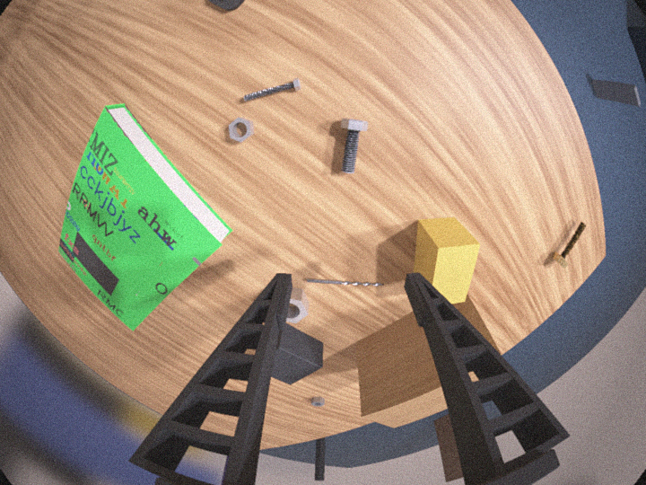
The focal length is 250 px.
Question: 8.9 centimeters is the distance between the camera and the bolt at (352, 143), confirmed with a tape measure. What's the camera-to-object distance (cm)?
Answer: That's 8.9 centimeters.

